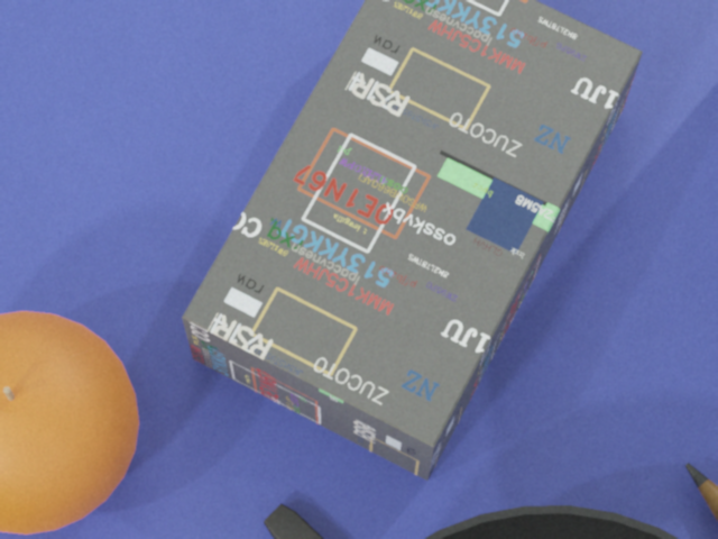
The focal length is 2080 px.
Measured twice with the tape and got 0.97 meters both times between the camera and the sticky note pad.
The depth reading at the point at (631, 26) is 0.852 meters.
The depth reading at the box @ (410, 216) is 0.763 meters.
